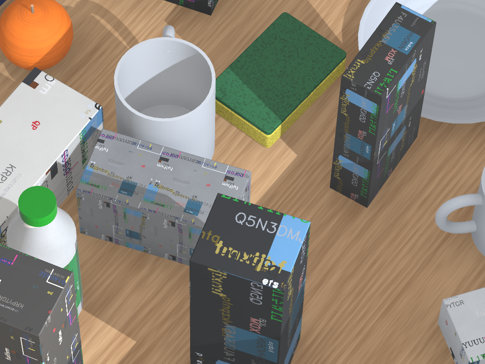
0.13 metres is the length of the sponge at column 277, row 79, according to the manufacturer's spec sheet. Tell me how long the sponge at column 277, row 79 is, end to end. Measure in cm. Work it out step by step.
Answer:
Actual size: about 13.0 cm (given)
No estimate is needed, so the answer is 13.0 cm.
